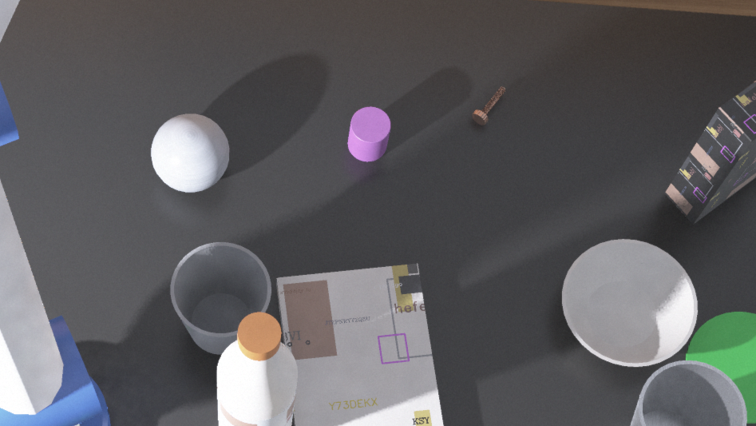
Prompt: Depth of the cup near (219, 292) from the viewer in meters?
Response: 1.3 metres

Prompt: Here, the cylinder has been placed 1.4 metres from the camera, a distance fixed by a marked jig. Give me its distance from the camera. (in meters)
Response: 1.4 metres

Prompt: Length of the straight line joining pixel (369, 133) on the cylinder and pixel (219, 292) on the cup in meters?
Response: 0.2 metres

